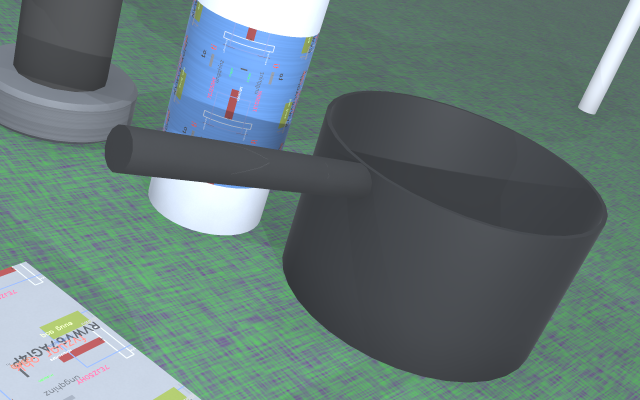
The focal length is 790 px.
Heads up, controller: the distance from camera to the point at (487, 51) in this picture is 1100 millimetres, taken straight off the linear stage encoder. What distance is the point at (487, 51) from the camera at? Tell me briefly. The camera is separated from the point at (487, 51) by 1100 millimetres.
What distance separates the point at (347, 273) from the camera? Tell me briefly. Seen from the camera, the point at (347, 273) lies at a depth of 401 millimetres.
